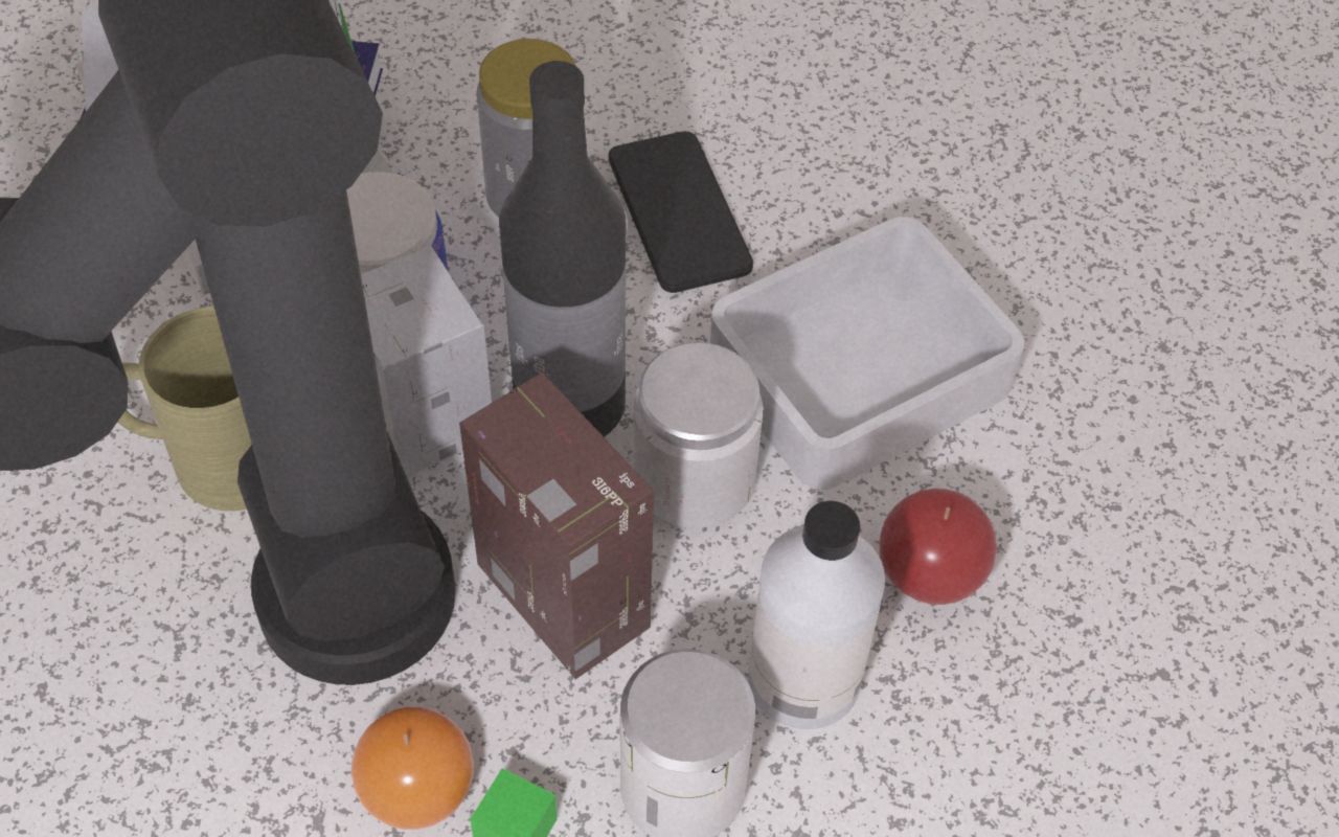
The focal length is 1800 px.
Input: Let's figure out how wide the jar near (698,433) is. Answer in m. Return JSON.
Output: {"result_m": 0.078}
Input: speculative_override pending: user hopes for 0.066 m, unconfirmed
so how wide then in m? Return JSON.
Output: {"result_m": 0.078}
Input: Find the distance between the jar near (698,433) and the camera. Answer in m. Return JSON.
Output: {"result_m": 1.088}
